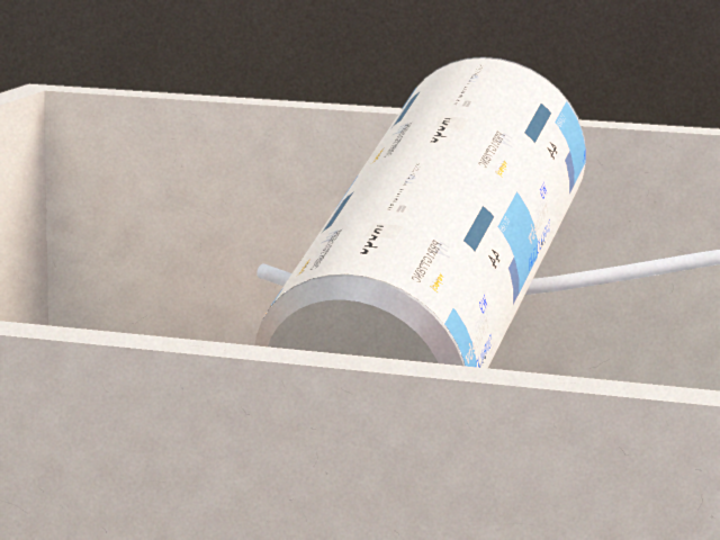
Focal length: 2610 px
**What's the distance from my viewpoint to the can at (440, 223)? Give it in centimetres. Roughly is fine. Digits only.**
63

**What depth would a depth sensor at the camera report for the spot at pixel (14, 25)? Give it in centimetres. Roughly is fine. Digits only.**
128

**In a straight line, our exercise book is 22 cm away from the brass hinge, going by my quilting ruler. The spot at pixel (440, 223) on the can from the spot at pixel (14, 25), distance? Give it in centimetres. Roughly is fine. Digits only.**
68

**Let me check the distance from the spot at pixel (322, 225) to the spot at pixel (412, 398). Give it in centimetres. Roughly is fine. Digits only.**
32

